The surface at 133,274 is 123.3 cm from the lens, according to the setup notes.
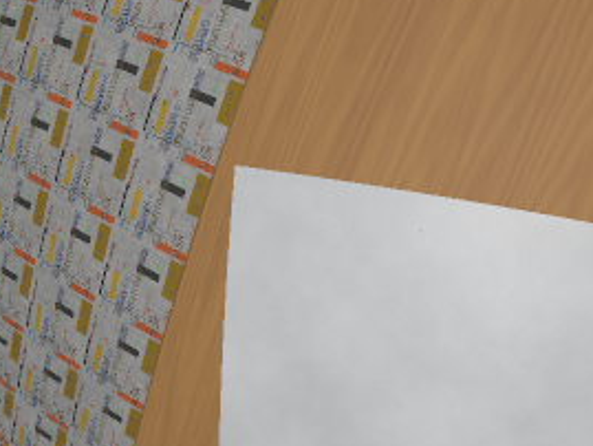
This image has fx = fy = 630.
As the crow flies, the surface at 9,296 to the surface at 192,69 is 70 cm.
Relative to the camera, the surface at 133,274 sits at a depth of 123.3 cm.
